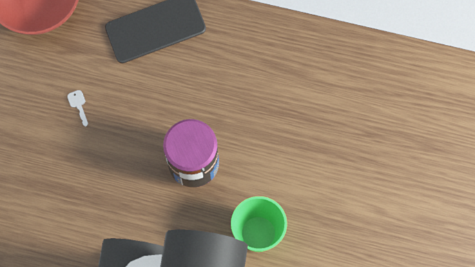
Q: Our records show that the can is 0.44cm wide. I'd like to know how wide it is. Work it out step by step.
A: 0.44cm can't be right, so I'll go by the picture.
Distance from the camera: about 152.1 cm
Opposite edges: (165, 156), (218, 150)
Span in pixels = sqrt((218 - 165)^2 + (156 - 150)^2) = 53 px
Focal length: about 1110 px
Physical span = distance from the camera * span in pixels / focal length = 152.1 * 53 / 1110 = 7.3 cm
